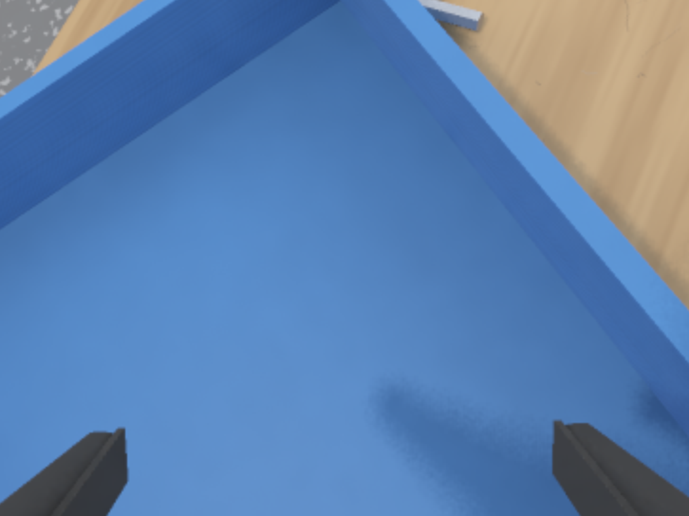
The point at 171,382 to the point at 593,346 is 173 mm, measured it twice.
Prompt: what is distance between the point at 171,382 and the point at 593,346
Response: The segment joining the point at 171,382 and the point at 593,346 has a length of 173 mm.

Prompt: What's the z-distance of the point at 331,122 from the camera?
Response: Seen from the camera, the point at 331,122 lies at a depth of 297 mm.

